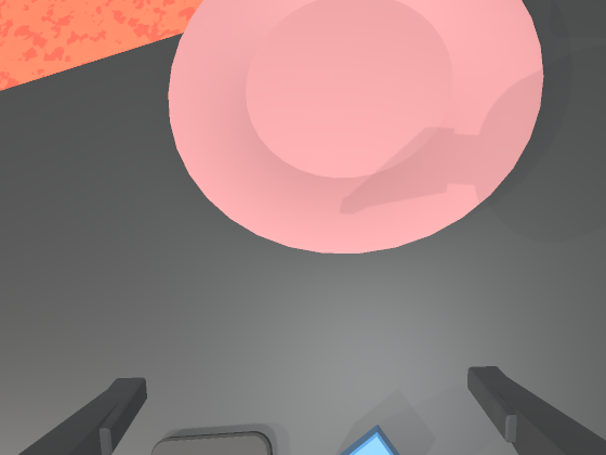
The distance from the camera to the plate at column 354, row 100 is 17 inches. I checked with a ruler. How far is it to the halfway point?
8.5 inches
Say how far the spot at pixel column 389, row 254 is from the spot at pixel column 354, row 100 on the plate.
5.7 inches
